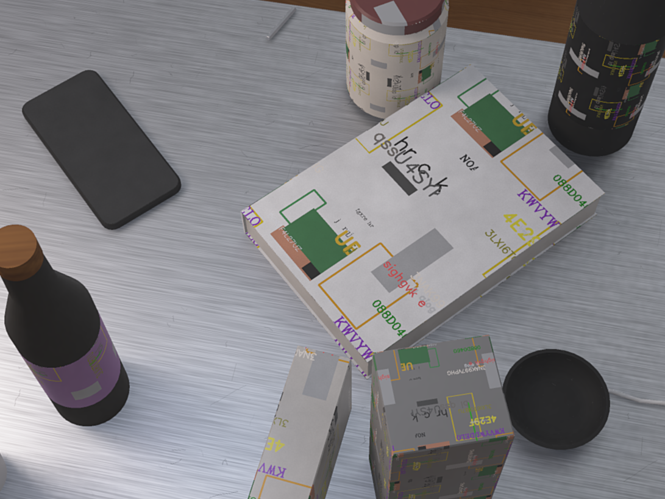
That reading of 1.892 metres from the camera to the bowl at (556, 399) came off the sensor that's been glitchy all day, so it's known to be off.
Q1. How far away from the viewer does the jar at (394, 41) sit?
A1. 0.892 metres

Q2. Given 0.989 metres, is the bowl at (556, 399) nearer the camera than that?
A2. yes

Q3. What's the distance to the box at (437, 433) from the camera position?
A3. 0.639 metres

